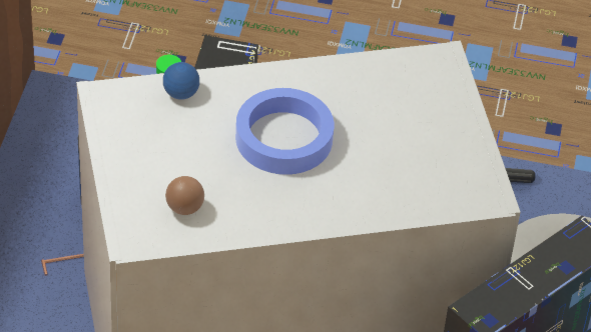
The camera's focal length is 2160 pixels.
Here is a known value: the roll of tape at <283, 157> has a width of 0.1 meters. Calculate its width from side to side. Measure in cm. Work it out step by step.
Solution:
True span = 10.0 cm (your figure)
Answer: 10.0 cm
